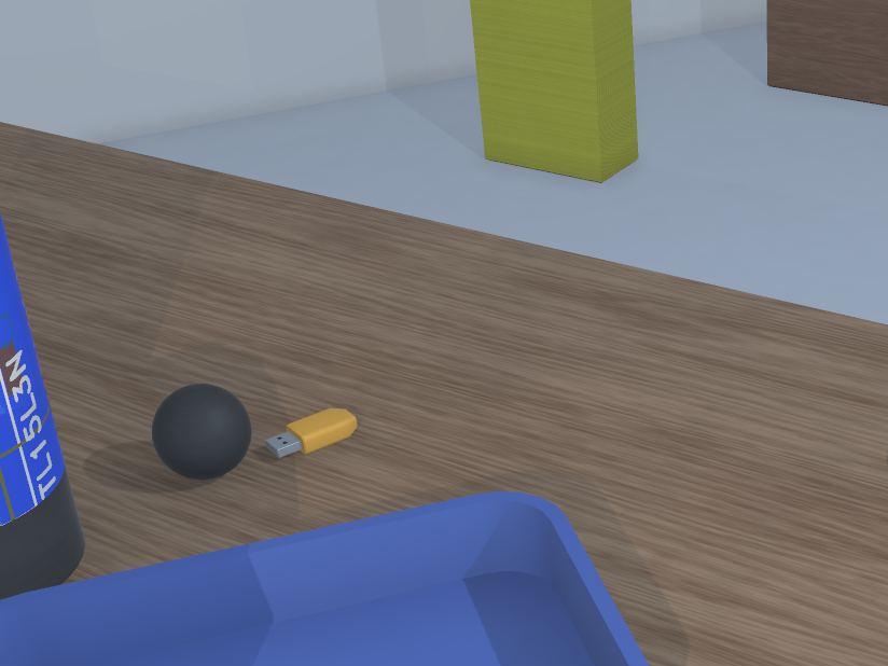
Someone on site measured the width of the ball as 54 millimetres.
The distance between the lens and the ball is 945 millimetres.
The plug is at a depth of 997 millimetres.
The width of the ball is 54 millimetres.
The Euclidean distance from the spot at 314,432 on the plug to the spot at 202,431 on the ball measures 73 millimetres.
